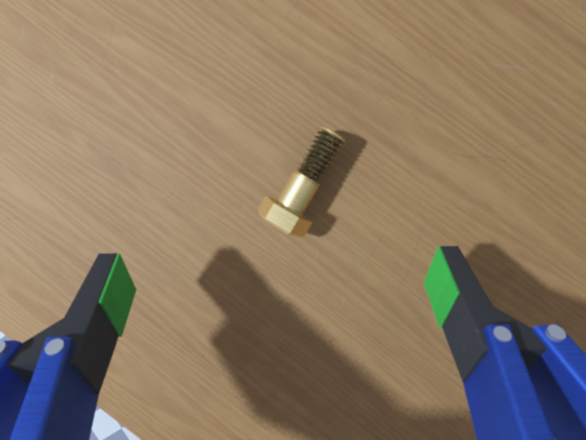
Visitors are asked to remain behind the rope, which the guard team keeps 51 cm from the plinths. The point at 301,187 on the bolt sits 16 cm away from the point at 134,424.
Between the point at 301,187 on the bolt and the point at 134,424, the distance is 16 cm.
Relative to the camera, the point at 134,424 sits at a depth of 20.9 cm.
